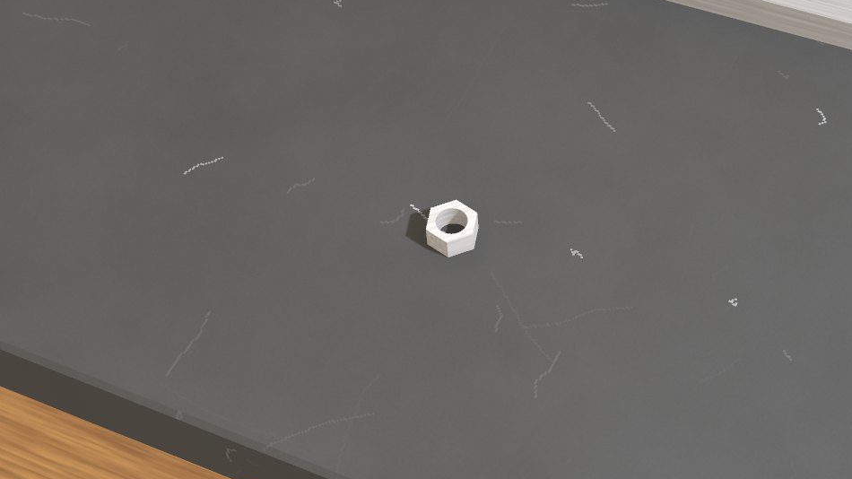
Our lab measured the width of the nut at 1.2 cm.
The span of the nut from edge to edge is 1.2 cm.
